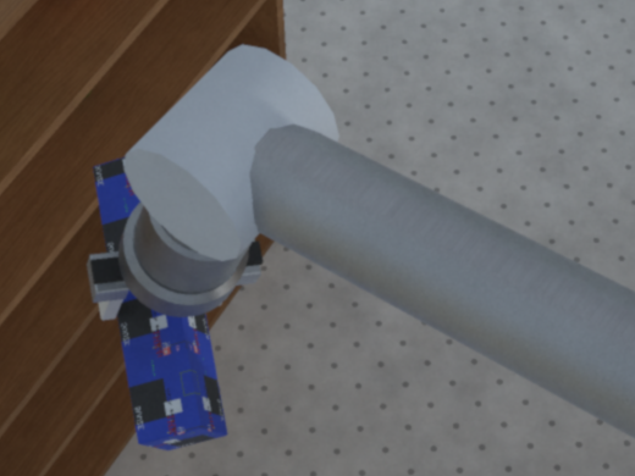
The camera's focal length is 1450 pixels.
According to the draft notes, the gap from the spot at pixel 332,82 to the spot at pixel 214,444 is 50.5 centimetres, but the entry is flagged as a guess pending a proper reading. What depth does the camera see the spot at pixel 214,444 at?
about 177.5 centimetres

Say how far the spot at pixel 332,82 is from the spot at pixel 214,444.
about 58.7 centimetres

